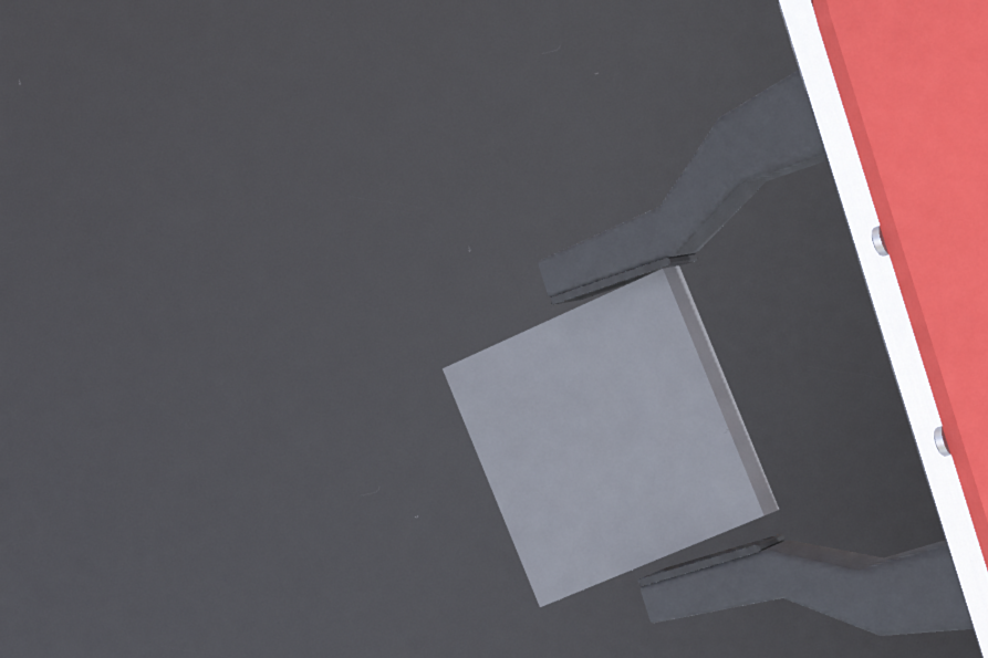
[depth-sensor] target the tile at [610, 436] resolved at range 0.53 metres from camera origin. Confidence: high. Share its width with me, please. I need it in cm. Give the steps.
Depth ≈ 53.0 cm (your figure)
Edges: (489, 483), (727, 386)
Size in the image = √((727 - 489)² + (483 - 386)²) = 257 px
Focal length ≈ 3050 px
Physical size = depth × size in the image / focal length = 53.0 × 257 / 3050 = 4.5 cm
